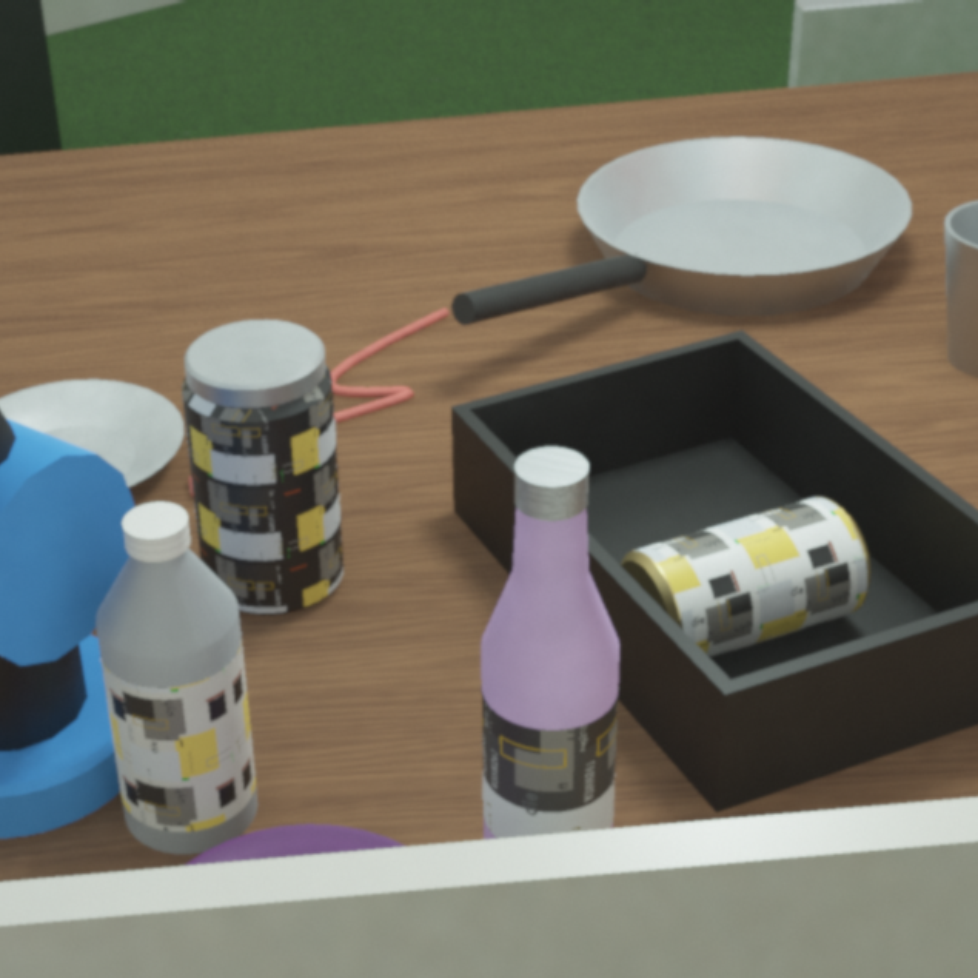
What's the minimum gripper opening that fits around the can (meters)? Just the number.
0.064

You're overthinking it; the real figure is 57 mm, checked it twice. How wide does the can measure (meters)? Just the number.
0.057

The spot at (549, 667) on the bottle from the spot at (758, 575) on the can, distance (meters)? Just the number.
0.213

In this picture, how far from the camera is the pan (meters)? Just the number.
1.316

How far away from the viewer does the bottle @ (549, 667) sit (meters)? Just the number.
0.728

